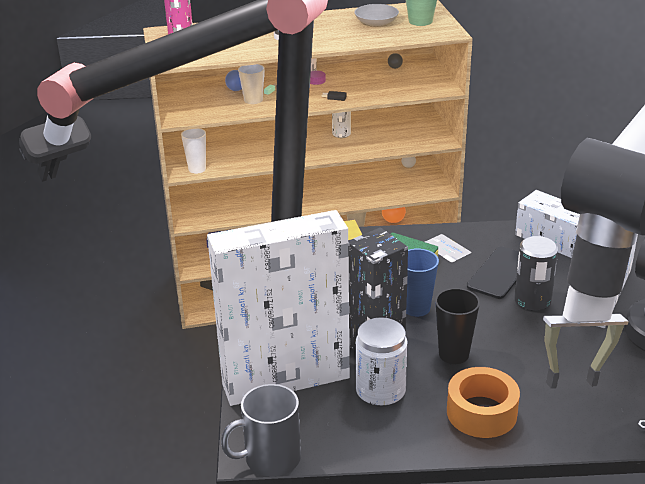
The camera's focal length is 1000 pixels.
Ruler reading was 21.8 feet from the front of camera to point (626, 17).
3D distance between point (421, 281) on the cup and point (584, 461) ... 1.9 feet
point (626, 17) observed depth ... 21.8 feet
